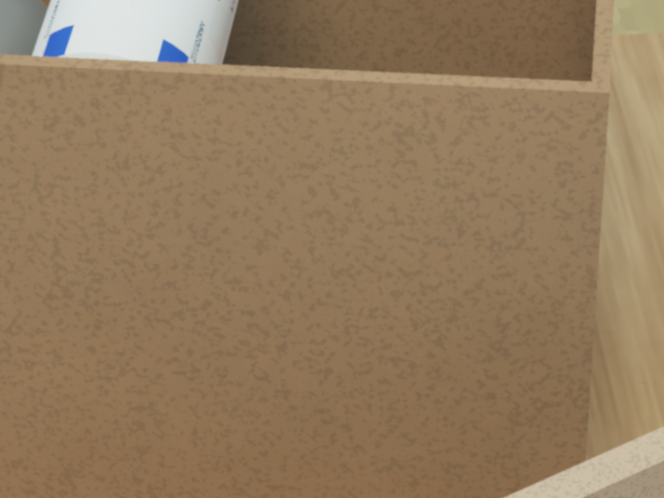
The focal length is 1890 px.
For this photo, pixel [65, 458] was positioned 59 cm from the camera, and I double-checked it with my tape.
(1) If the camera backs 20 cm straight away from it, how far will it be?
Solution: That would be 79 cm.
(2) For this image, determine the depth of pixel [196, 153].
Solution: That's 50.7 cm.
